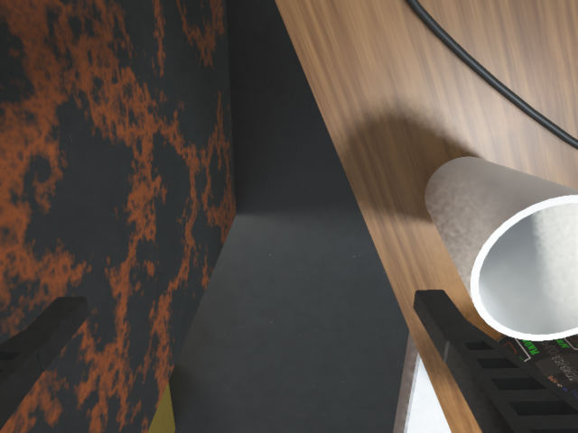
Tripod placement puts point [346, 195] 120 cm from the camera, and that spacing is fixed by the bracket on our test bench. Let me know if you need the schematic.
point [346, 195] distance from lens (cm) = 120
